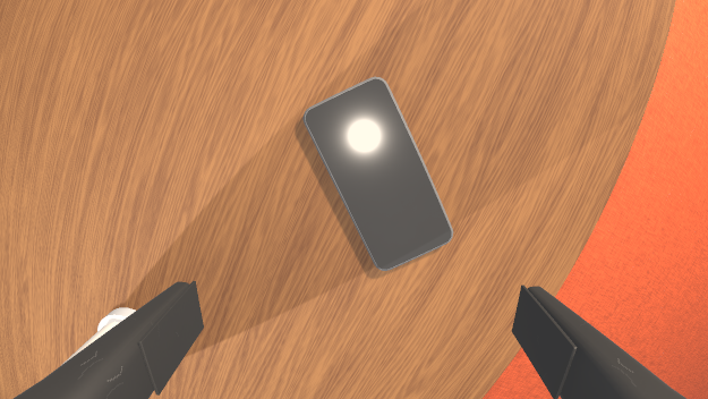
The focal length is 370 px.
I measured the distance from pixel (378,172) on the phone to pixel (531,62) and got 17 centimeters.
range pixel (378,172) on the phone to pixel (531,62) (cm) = 17
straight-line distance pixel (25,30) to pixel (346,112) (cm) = 40
